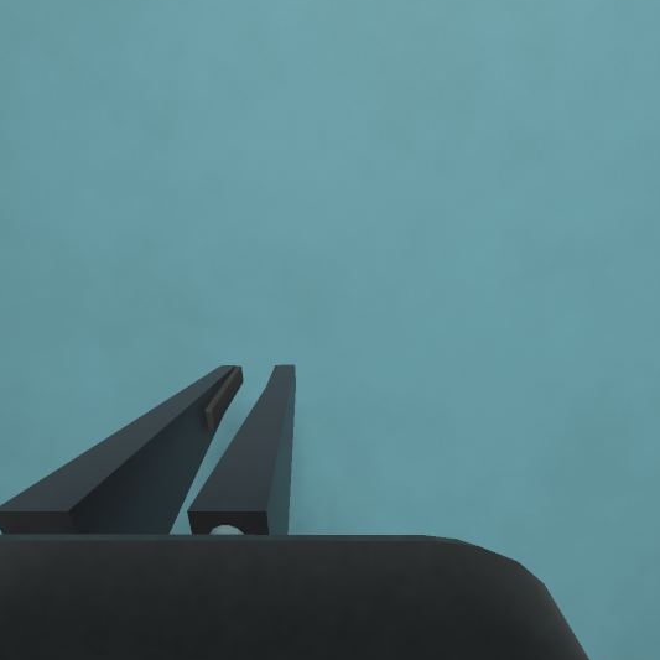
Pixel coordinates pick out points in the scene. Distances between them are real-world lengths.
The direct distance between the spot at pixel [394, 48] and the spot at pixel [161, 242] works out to 4.9 inches.
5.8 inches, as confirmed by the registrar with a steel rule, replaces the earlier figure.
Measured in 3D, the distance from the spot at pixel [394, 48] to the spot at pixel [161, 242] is 5.8 inches.
